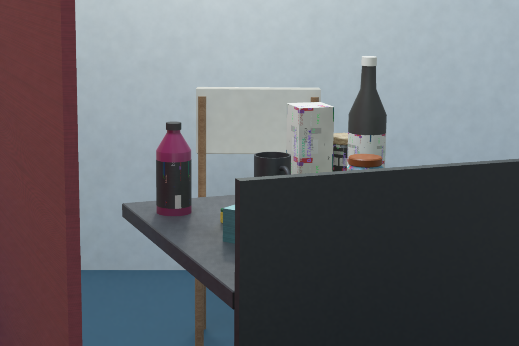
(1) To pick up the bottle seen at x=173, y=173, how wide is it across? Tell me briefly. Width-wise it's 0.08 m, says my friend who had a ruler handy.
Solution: 0.08 m
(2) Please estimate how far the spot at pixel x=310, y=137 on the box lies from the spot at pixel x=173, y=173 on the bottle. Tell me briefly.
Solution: Straight line: 0.36 m.
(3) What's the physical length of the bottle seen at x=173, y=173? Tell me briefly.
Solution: 0.22 m end to end.
